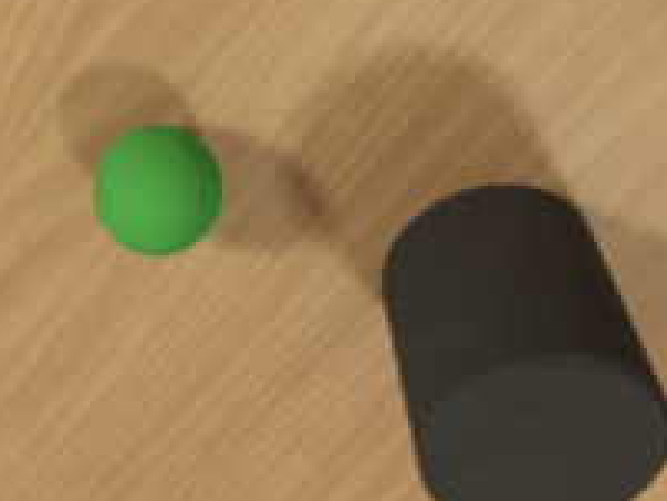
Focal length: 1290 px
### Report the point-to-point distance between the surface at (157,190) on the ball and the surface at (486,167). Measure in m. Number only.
0.069

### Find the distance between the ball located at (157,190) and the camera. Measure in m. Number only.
0.236

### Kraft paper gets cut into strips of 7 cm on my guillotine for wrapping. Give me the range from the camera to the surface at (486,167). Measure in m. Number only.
0.268

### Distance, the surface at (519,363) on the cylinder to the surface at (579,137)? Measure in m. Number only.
0.06

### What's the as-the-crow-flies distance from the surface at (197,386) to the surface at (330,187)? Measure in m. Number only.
0.059

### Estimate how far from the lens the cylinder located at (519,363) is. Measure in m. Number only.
0.225

